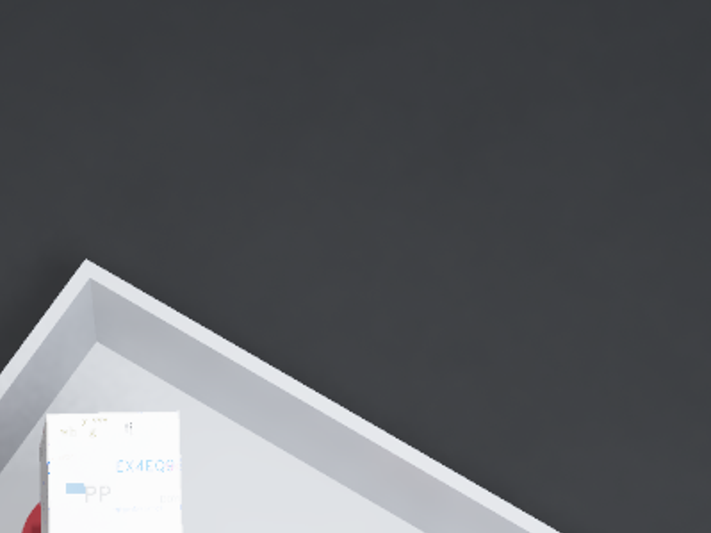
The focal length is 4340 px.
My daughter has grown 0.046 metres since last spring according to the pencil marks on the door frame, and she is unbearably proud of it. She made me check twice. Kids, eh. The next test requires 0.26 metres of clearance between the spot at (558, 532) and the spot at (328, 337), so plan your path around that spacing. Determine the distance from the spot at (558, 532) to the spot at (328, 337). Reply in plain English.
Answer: Roughly 0.19 metres in a straight line.
